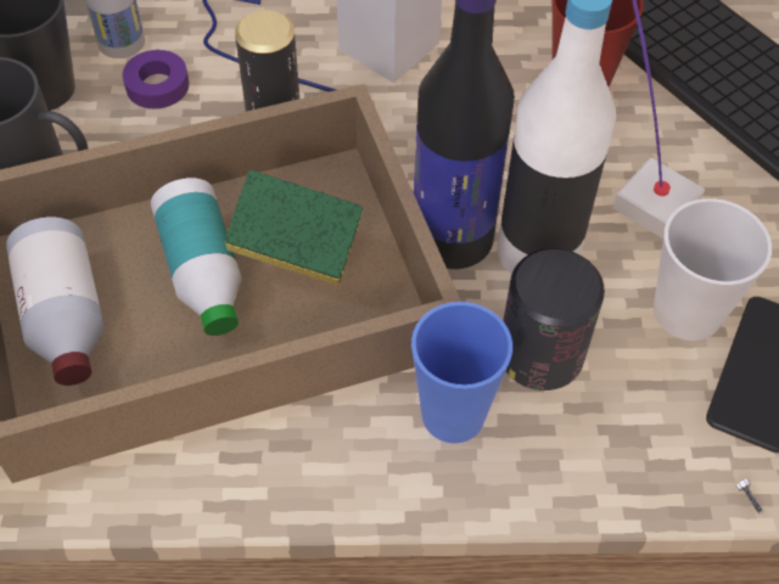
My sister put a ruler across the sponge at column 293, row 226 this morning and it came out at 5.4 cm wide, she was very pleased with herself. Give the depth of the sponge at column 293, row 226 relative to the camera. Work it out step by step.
Actual size = 5.4 cm, as given
Endpoints: (280, 267), (306, 187)
Size in pixels = sqrt((306 - 280)^2 + (267 - 187)^2) = 84 px
Focal length: about 1130 px
Depth = focal length * actual size / size in pixels = 1130 * 5.4 / 84 = 72.6 cm
